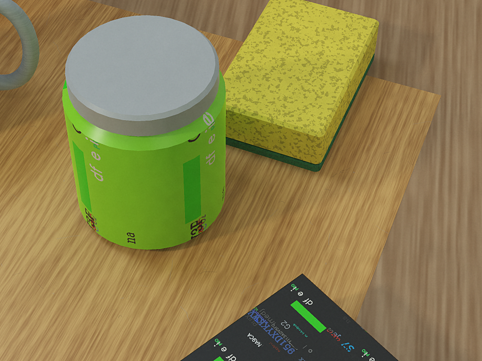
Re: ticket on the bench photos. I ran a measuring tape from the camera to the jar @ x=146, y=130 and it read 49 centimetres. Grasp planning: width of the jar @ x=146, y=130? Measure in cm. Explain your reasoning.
Distance from the camera: about 49.0 cm (as stated)
Edge pixels: (67, 132), (225, 132)
Apparent size = 225 - 67 = 158 px
Focal length: about 1060 px
True size = distance from the camera * apparent size / focal length = 49.0 * 158 / 1060 = 7.3 cm
